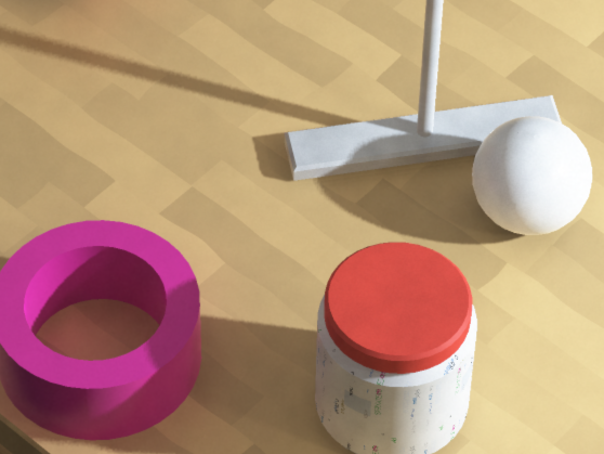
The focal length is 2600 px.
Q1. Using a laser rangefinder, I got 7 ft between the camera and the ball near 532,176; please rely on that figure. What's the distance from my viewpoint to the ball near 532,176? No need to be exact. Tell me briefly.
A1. 7 ft.

